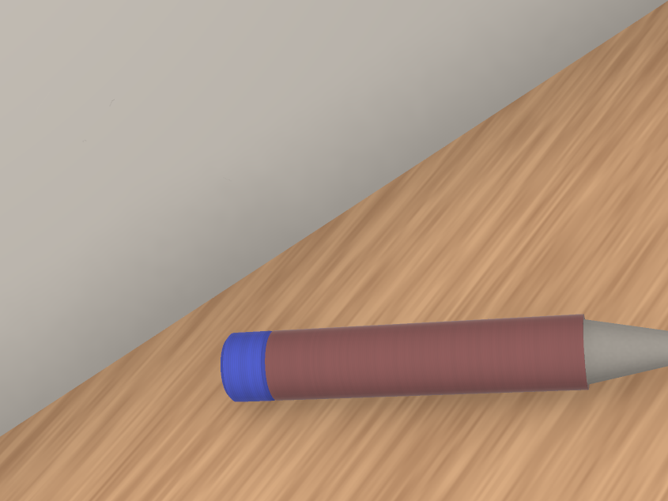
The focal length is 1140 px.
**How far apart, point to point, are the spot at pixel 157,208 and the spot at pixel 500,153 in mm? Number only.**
89

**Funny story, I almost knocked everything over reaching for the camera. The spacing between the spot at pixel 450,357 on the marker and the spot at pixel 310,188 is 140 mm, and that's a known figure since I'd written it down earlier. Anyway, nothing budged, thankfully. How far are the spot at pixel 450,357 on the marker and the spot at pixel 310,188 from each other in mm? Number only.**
140

